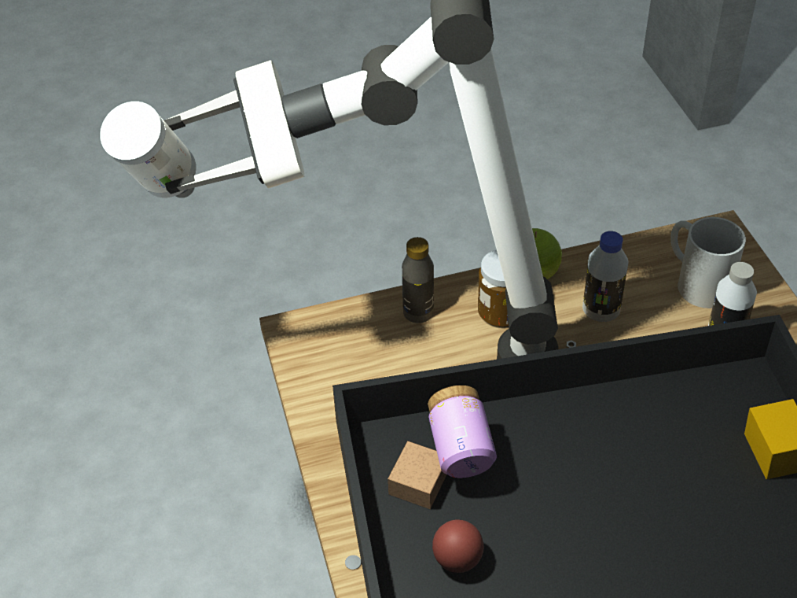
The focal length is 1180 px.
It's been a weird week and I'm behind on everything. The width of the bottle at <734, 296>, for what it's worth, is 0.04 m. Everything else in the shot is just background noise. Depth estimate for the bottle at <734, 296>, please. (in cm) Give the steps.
Physical size = 4.0 cm (your figure)
Edges: (716, 291), (753, 300)
Size in the image = sqrt((753 - 716)^2 + (300 - 291)^2) = 38 px
Depth = focal length * physical size / size in the image = 1180 * 4.0 / 38 = 124.2 cm
